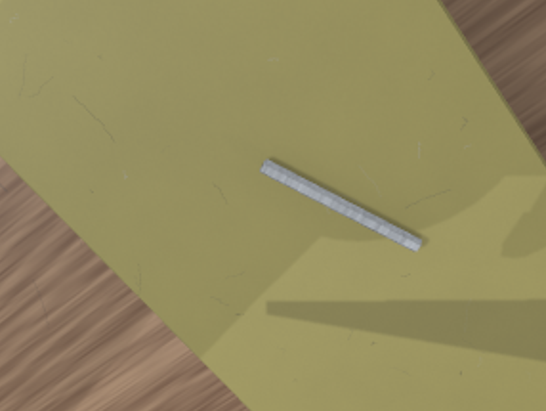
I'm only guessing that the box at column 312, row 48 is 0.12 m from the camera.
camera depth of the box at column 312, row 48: 0.15 m
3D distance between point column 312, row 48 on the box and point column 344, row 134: 0.022 m
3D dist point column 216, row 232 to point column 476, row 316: 0.072 m
